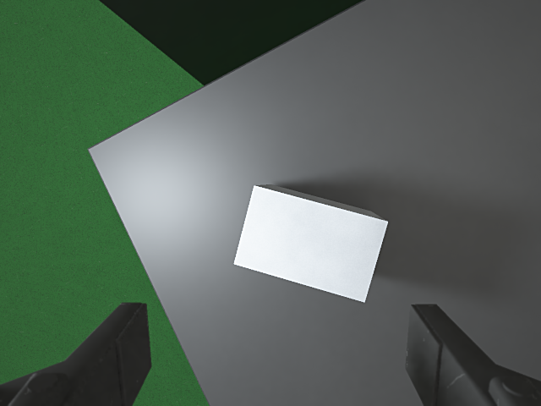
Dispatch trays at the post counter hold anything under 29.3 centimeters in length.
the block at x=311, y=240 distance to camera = 27.2 centimeters
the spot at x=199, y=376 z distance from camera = 38.6 centimeters
